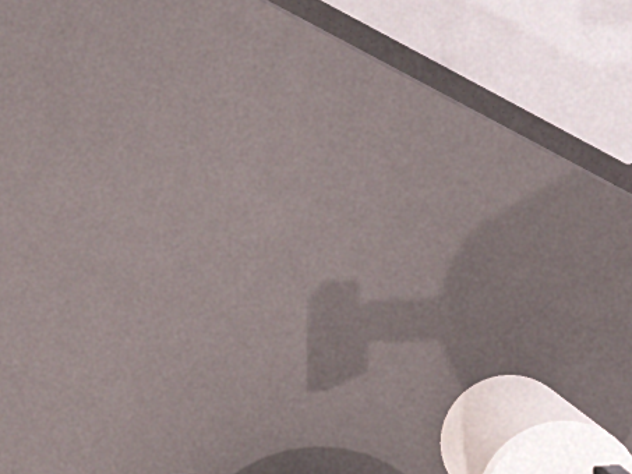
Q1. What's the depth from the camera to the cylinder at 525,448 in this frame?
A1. 142 mm

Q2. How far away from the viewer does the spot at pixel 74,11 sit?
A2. 172 mm

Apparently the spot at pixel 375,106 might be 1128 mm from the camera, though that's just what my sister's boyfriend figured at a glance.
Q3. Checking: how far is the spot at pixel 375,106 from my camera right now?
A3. 176 mm

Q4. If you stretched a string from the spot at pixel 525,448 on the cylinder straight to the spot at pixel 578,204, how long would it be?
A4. 89 mm

